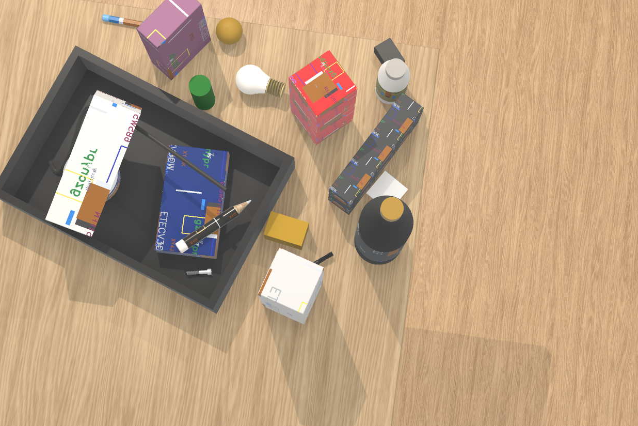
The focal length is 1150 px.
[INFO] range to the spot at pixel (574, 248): 2.65 meters
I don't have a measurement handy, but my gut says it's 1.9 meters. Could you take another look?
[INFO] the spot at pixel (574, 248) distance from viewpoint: 2.65 meters
